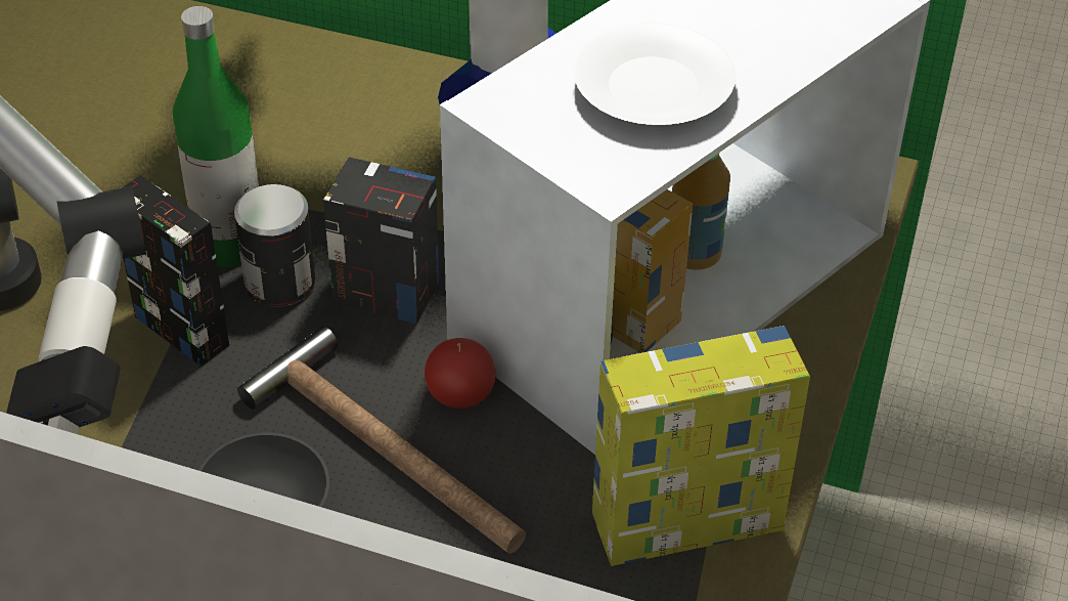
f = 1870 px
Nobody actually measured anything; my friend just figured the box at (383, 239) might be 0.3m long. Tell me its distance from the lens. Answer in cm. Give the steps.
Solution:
Actual size ≈ 15.9 cm
Opposite edges: (378, 164), (384, 314)
Apparent size = √((384 - 378)² + (314 - 164)²) = 150 px
Distance from the camera = focal length × actual size / apparent size = 1870 × 15.9 / 150 = 198.2 cm
